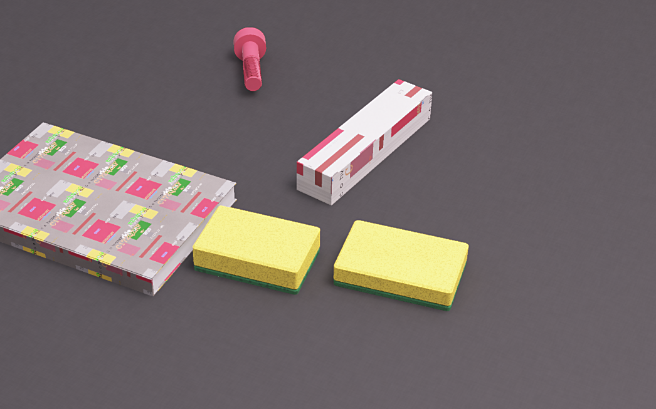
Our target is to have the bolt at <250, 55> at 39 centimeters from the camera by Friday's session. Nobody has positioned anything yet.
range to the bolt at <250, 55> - 142 centimeters.
